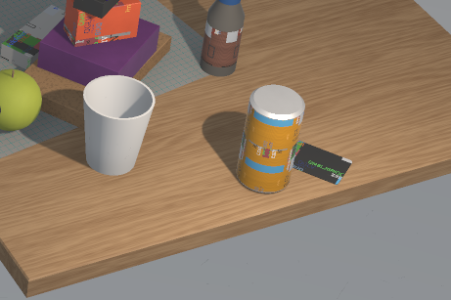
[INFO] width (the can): 0.06 m.
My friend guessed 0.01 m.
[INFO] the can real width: 0.06 m.
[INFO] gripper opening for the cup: 0.08 m.
